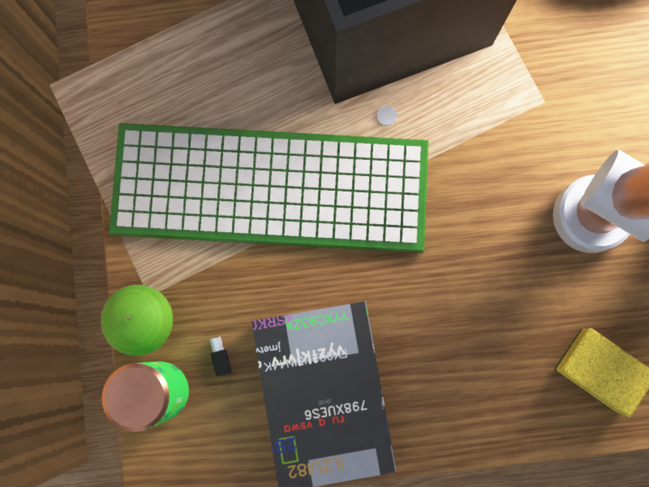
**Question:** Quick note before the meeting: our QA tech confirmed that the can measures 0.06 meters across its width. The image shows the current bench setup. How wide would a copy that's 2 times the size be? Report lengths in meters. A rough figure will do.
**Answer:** It works out to 0.12 meters.

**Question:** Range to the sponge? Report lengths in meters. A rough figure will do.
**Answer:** The camera is 0.83 meters from the sponge.

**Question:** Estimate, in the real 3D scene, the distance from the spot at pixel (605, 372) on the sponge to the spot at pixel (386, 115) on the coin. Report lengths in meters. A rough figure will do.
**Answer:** Straight line: 0.35 meters.

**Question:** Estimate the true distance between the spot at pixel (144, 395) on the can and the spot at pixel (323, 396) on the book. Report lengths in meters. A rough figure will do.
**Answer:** Straight line: 0.18 meters.

